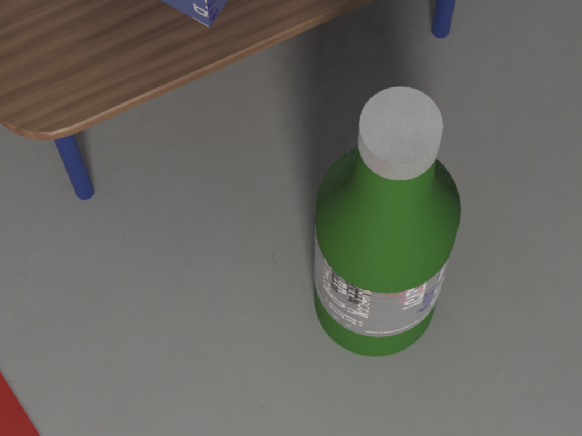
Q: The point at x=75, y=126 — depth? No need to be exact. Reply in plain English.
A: The distance from the camera to the point at x=75, y=126 is 70 centimetres.
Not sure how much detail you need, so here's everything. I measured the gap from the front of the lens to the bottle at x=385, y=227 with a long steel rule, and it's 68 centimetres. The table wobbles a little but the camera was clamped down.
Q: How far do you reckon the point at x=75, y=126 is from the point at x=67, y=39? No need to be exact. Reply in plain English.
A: Going straight from the point at x=75, y=126 to the point at x=67, y=39 covers 4 centimetres.
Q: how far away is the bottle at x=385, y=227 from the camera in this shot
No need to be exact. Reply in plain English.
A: The depth of the bottle at x=385, y=227 is 68 centimetres.
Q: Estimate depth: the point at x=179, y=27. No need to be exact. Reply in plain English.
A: The camera sees the point at x=179, y=27 at a depth of 76 centimetres.
